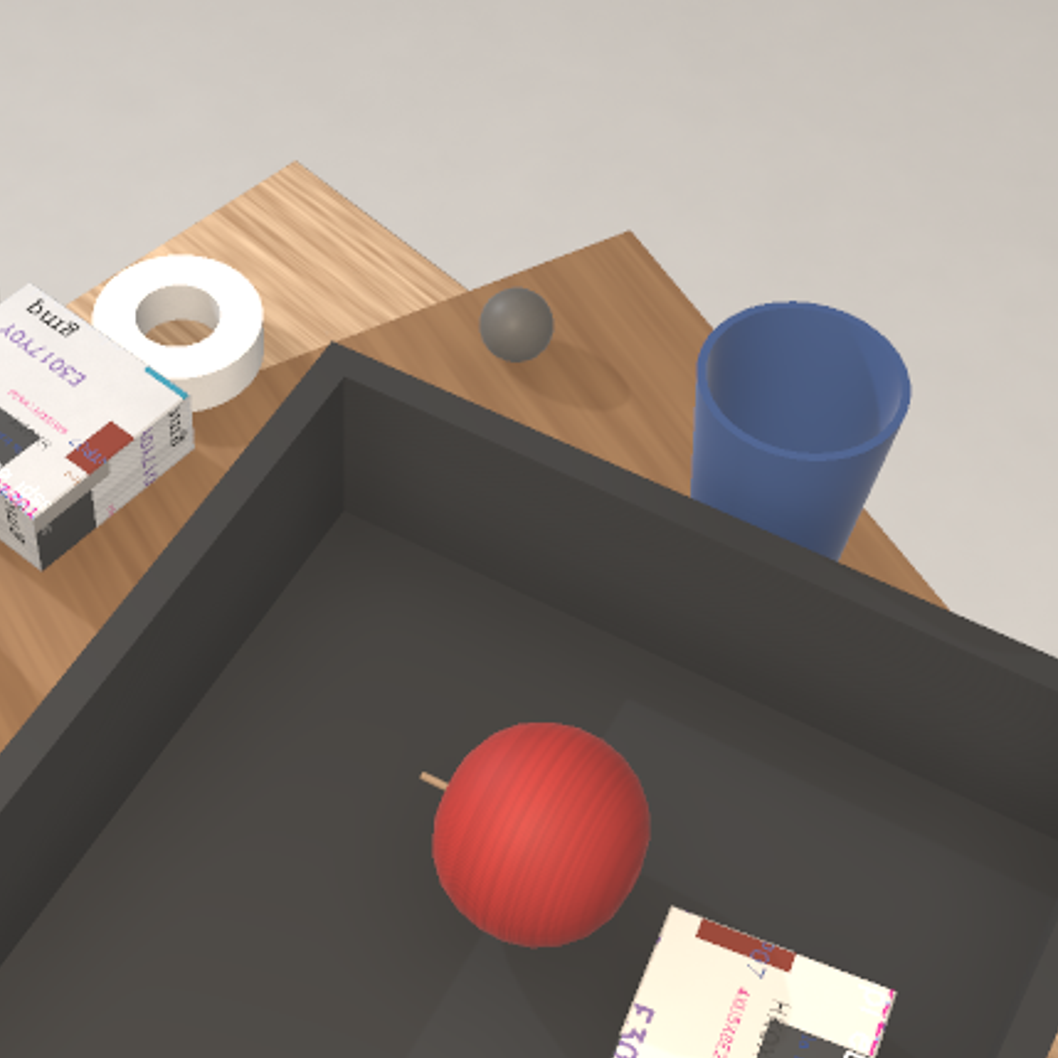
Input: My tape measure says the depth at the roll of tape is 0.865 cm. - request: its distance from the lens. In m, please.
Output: About 0.865 metres, going by the photo. Is 0.865 cm a typo?
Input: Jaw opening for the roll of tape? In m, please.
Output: 0.067 metres
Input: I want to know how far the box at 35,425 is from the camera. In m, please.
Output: 0.8 metres
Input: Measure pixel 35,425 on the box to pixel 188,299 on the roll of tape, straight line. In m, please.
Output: 0.097 metres
